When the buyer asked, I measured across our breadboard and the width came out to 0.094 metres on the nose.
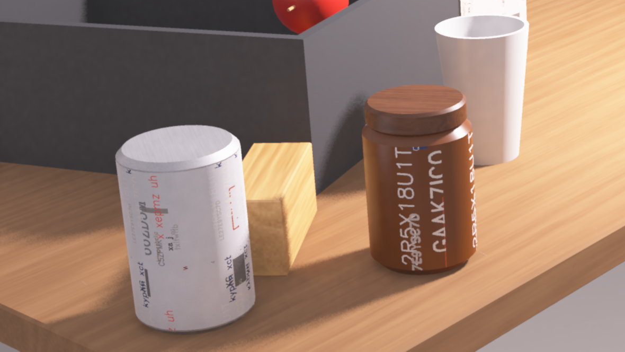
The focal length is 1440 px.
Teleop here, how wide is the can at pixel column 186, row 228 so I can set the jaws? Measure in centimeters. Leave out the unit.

7.3

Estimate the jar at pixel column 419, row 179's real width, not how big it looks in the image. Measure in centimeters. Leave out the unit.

6.9

